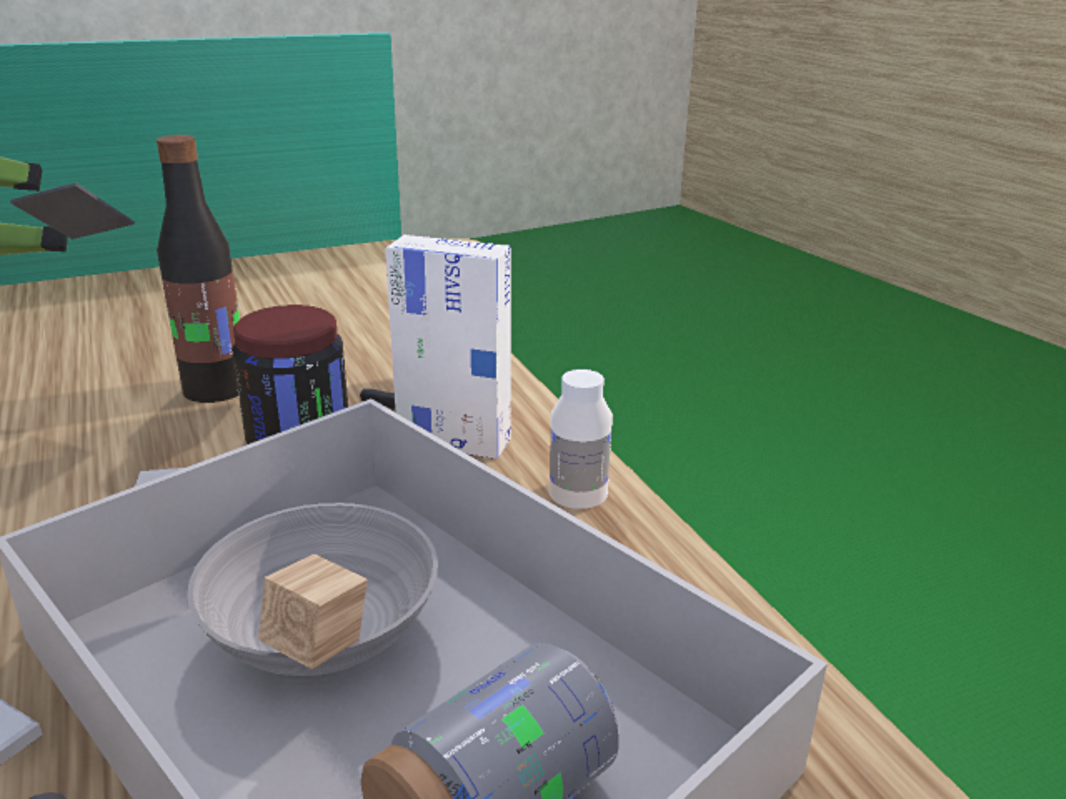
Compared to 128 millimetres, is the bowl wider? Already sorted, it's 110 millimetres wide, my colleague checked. No
